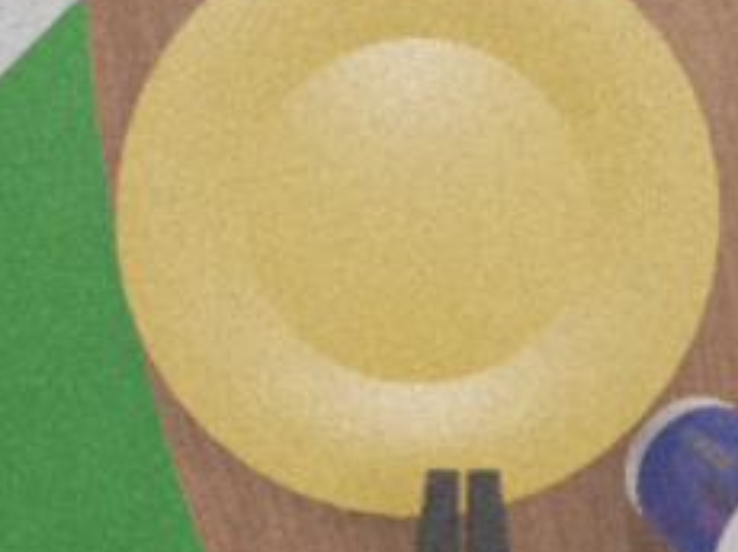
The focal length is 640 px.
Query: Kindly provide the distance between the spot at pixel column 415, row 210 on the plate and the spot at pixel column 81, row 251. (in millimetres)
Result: 151 millimeters
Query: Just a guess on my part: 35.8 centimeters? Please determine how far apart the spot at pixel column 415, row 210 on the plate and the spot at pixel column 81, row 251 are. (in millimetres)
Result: 151 millimeters
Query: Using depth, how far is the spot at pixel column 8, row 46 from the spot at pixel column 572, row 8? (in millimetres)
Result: 1301 millimeters
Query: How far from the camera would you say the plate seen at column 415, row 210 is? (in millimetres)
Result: 255 millimeters
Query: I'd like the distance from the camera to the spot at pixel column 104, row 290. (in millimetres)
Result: 272 millimeters
